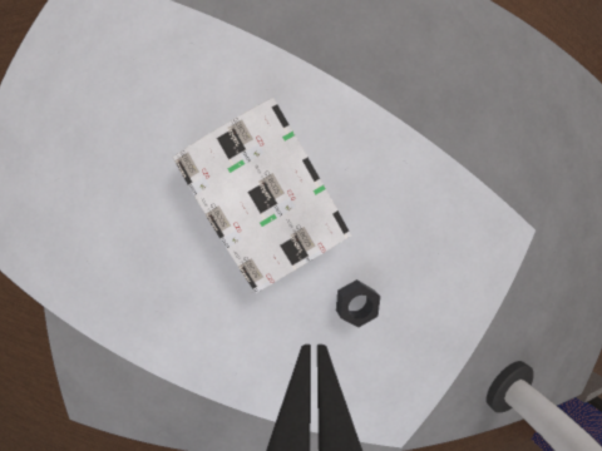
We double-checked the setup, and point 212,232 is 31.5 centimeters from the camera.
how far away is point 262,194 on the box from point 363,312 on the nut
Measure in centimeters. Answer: 17.6 centimeters
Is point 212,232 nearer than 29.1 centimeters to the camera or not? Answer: no
